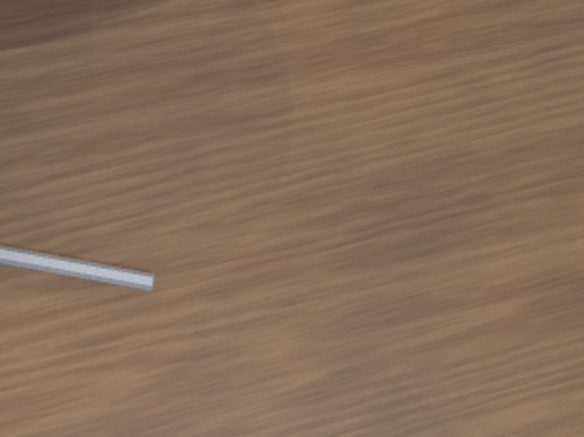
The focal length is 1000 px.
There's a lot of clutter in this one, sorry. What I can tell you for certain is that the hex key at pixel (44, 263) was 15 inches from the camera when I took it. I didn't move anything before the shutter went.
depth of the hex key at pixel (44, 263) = 15 inches
